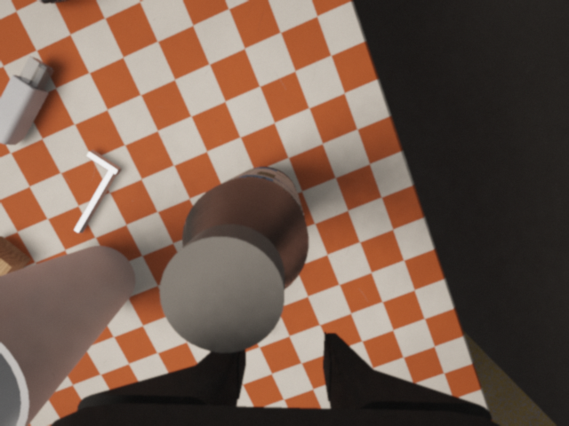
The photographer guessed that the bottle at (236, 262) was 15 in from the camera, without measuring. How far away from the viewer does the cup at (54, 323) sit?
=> 5.8 in.
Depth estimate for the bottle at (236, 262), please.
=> 3 in.
